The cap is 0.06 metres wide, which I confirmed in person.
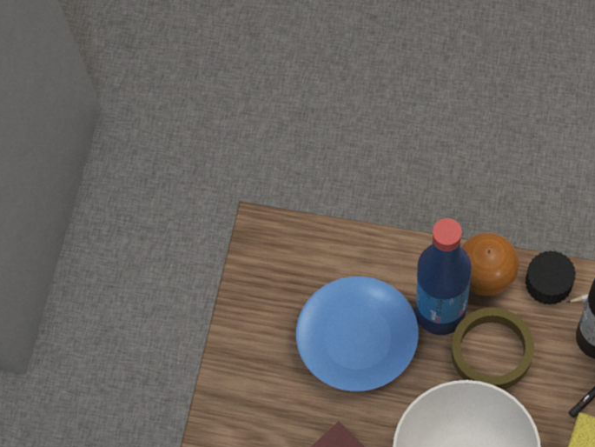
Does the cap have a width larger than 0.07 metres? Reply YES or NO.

NO.

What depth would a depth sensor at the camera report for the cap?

Depth: 1.77 metres.

